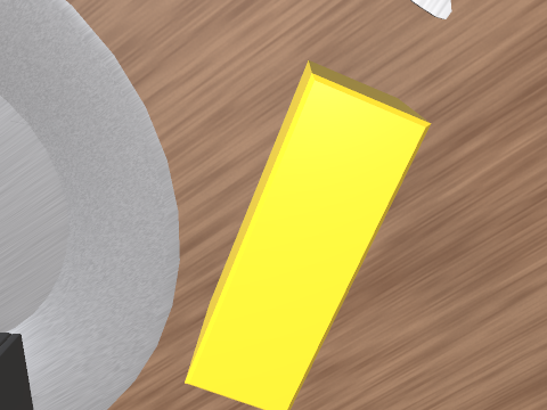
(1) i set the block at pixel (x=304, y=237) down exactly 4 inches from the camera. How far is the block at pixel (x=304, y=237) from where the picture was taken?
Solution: 4 inches
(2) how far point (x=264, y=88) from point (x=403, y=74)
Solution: 1.3 inches
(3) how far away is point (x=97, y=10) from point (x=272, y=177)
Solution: 2.4 inches
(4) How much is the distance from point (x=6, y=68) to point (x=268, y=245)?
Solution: 2.8 inches
